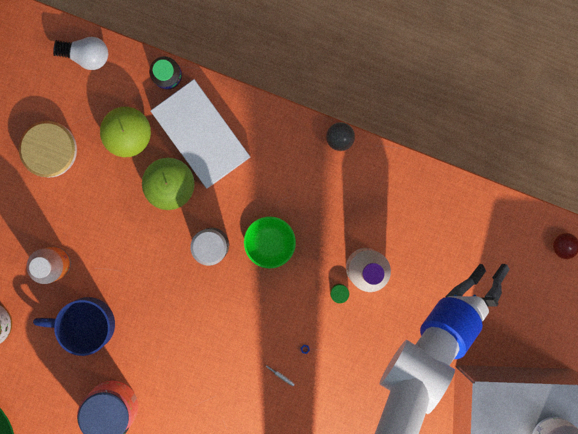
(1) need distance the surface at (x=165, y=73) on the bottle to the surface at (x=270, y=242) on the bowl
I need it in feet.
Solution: 1 foot.
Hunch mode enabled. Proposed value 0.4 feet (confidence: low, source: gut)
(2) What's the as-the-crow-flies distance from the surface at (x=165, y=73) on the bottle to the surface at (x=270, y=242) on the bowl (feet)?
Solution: 1 foot.
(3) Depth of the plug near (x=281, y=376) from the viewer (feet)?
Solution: 8.8 feet.
